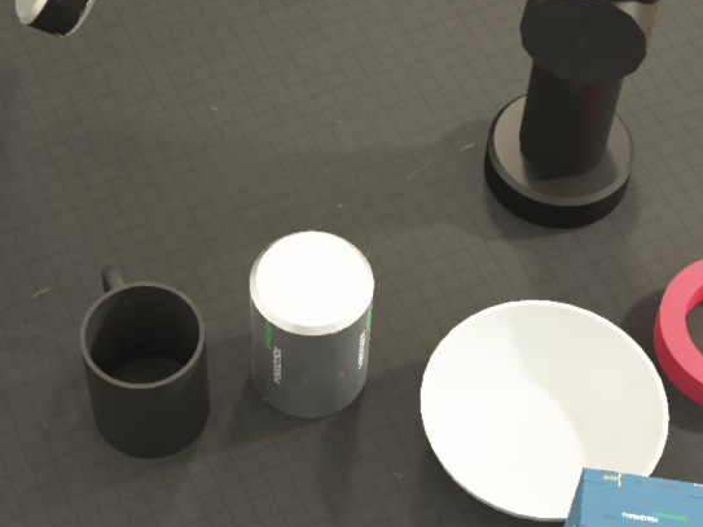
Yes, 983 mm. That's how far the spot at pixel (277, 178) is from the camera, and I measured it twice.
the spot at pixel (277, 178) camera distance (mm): 983
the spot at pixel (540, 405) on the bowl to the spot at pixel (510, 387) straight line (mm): 18
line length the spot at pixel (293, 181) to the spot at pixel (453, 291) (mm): 115
